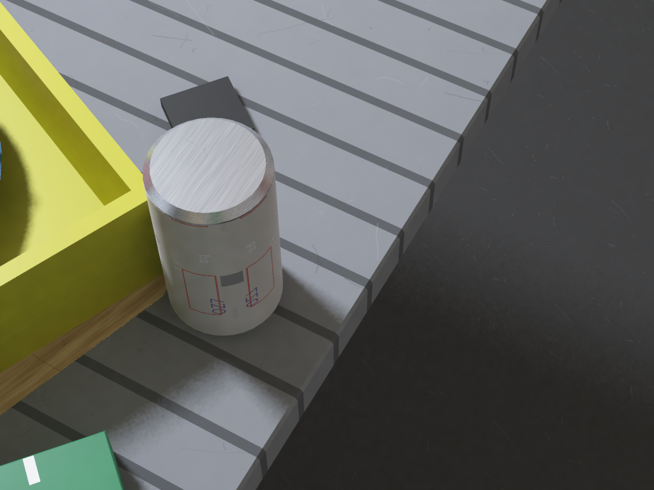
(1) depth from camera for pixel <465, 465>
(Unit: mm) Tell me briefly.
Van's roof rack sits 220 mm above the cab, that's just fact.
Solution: 1617 mm or so.
